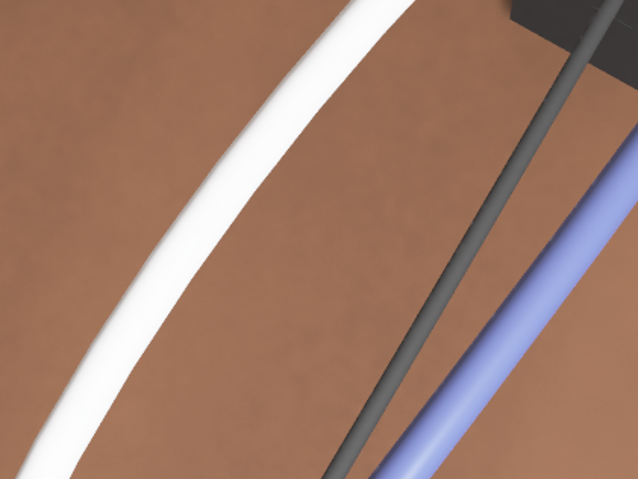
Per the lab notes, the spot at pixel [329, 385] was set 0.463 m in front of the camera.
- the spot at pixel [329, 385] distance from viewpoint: 0.463 m
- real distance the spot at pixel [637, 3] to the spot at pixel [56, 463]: 0.18 m
